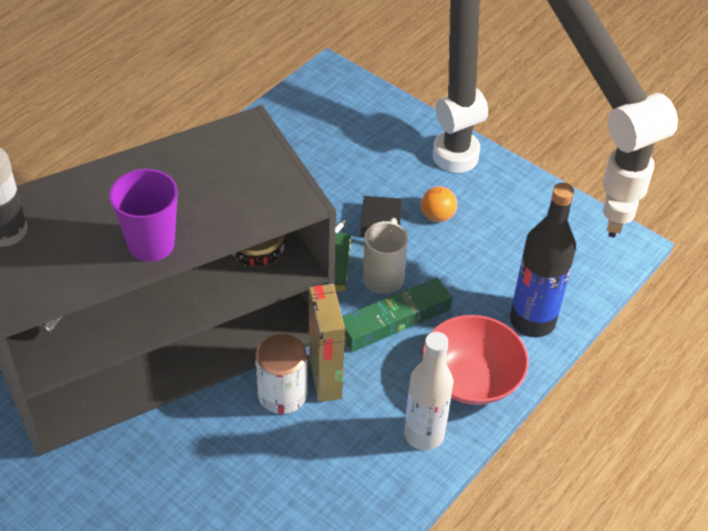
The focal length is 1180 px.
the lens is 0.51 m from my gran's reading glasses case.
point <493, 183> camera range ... 2.1 m
